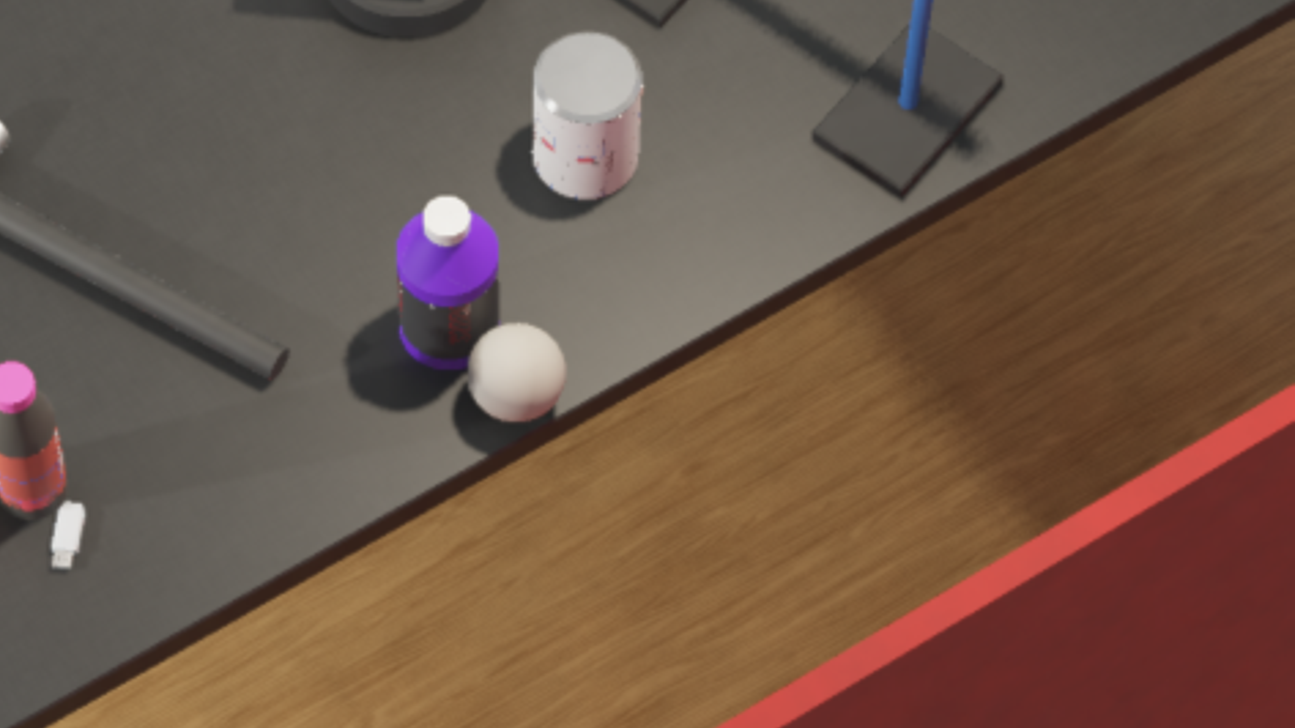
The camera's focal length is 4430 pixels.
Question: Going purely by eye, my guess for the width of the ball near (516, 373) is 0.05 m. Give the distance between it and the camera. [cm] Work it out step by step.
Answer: Physical size ≈ 6.4 cm
Edges: (469, 372), (565, 372)
Size in pixels = 565 − 469 = 96 px
Depth = focal length × physical size ÷ size in pixels = 4430 × 6.4 ÷ 96 = 295.3 cm
